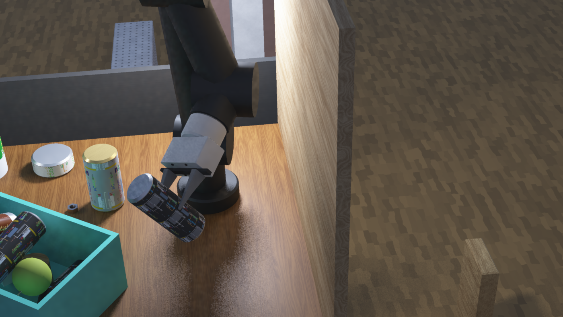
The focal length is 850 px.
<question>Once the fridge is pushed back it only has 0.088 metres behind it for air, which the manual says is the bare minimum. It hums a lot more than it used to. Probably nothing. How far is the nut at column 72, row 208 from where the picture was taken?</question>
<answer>about 1.7 metres</answer>
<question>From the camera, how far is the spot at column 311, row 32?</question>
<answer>about 1.3 metres</answer>
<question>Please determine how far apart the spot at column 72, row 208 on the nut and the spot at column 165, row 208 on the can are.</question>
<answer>about 0.4 metres</answer>
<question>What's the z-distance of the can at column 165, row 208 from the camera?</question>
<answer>about 1.3 metres</answer>
